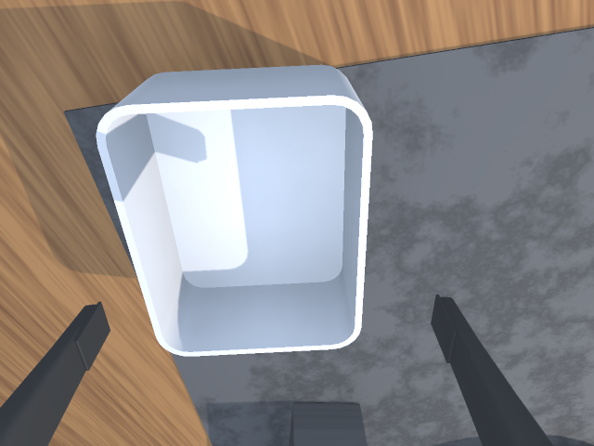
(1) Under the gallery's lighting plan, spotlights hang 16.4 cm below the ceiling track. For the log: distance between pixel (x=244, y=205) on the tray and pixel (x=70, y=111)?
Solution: 7.9 cm
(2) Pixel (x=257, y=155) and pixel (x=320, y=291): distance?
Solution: 7.5 cm
